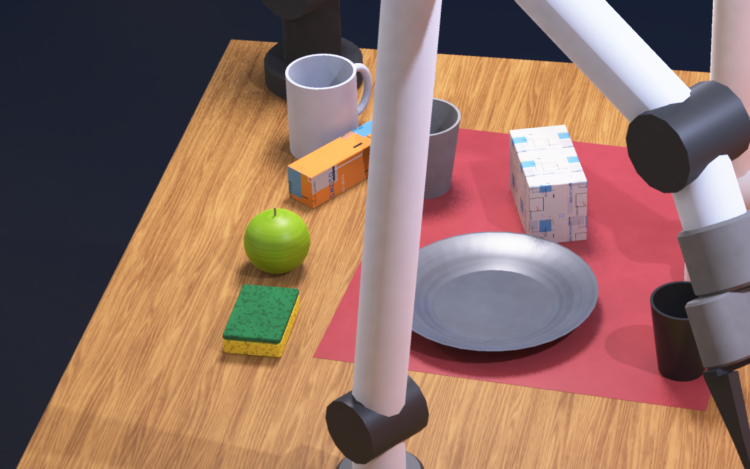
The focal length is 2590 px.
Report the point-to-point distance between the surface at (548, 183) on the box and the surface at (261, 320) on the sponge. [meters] approximately 0.36 meters
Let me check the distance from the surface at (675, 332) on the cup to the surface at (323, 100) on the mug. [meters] approximately 0.58 meters
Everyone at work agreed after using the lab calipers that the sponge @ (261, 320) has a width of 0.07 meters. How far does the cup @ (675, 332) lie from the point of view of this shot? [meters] approximately 2.71 meters
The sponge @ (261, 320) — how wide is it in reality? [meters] 0.07 meters
